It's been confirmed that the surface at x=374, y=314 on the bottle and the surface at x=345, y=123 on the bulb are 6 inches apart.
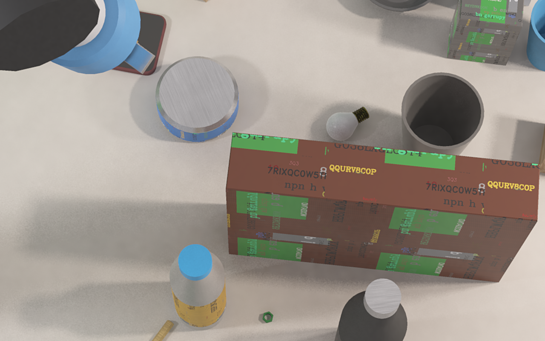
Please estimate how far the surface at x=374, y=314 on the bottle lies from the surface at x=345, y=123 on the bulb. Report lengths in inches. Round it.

6 inches

